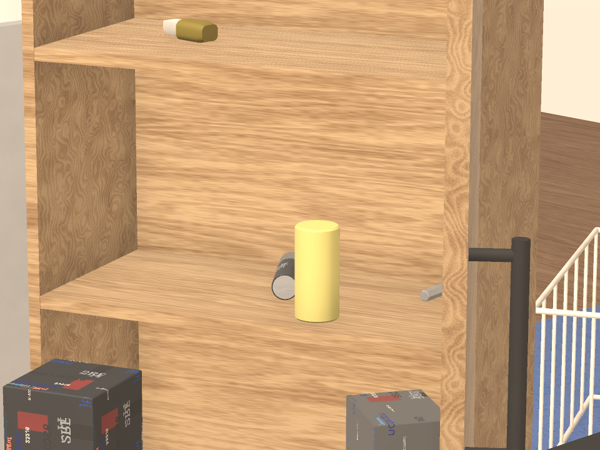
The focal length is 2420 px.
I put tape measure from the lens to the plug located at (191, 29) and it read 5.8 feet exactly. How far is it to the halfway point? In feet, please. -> 2.9 feet
